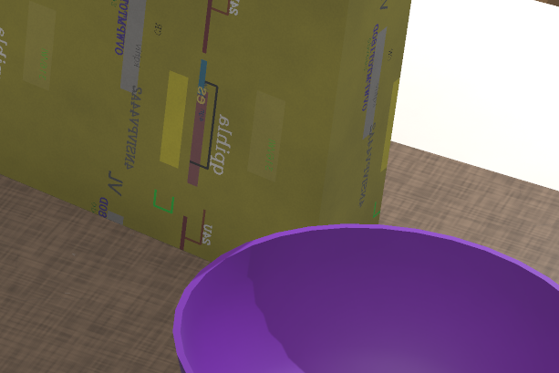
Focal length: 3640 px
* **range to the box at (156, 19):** 1.54 m
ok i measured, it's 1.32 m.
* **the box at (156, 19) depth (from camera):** 1.32 m
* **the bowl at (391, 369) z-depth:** 1.3 m
